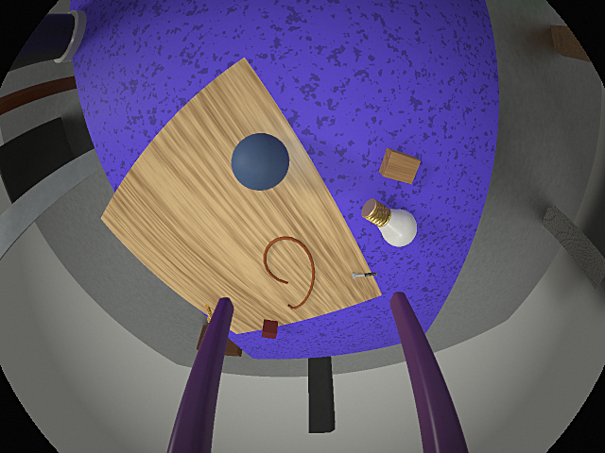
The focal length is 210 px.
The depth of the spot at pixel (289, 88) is 17.3 centimeters.
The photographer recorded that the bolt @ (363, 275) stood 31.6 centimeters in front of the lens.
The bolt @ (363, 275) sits 31.6 centimeters from the camera.
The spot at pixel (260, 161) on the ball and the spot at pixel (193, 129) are 10.6 centimeters apart.
